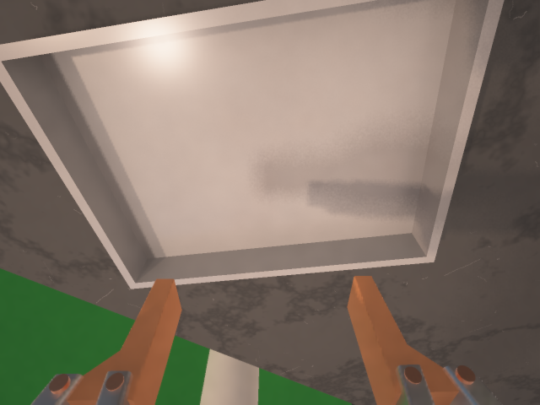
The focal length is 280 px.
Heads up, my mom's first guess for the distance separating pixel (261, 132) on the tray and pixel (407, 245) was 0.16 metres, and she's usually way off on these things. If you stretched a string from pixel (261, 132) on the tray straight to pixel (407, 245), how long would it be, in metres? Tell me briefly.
Roughly 0.14 metres.
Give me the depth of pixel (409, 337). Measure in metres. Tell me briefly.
About 0.31 metres.
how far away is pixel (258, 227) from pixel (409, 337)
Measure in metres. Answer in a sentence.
It's about 0.23 metres.
